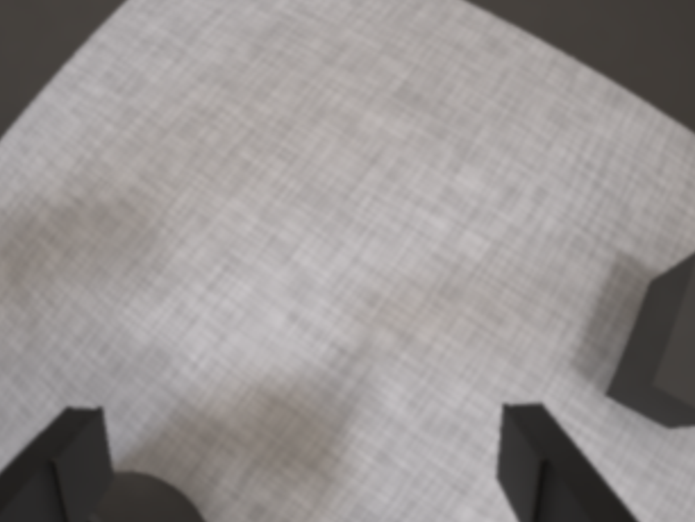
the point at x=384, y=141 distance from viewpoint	0.27 metres
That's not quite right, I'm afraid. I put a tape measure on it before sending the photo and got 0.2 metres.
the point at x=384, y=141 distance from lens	0.2 metres
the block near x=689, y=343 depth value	0.14 metres
